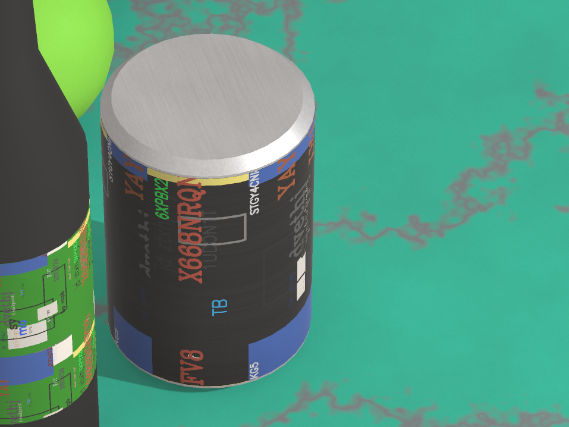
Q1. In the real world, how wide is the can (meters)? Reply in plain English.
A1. In reality, the can is 0.073 m wide.

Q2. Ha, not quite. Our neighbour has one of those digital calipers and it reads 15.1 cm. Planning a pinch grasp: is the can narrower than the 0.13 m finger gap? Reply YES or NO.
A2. NO

